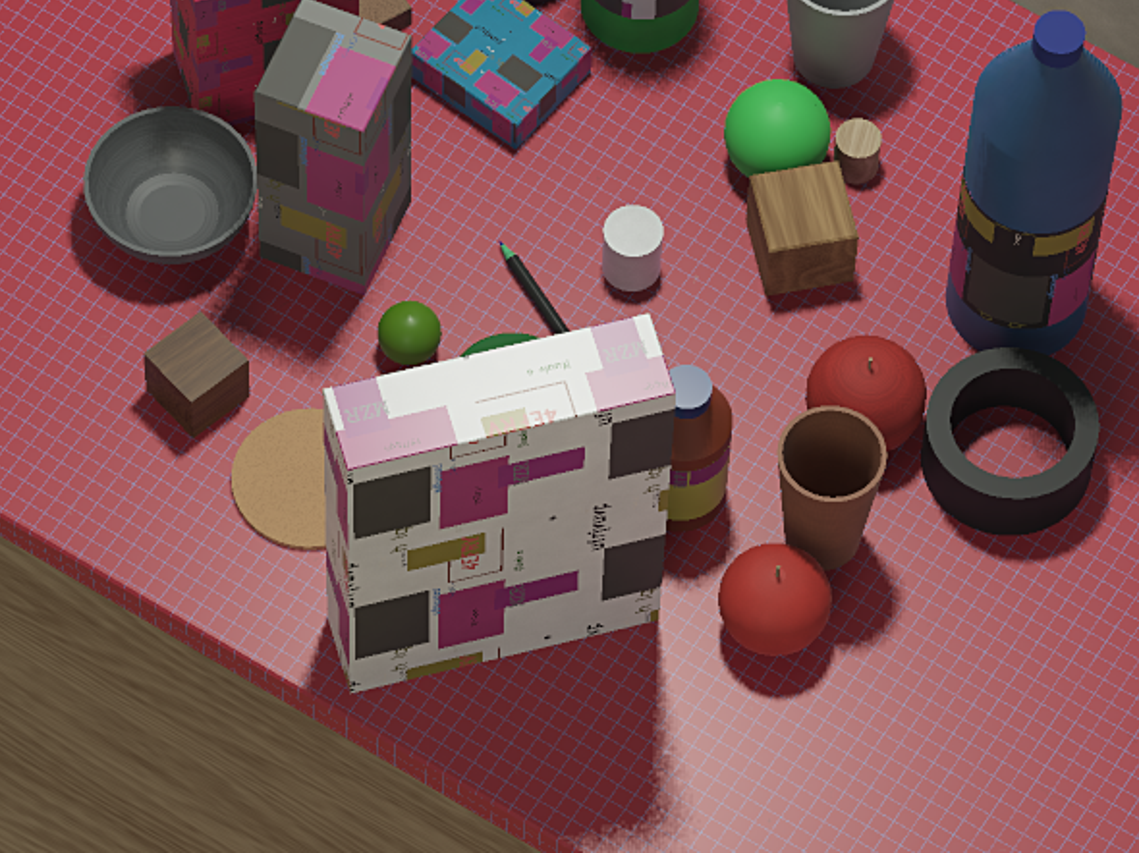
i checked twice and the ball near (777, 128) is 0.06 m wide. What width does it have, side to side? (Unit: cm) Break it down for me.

Actual span = 6.0 cm (given)
No estimate is needed, so the answer is 6.0 cm.
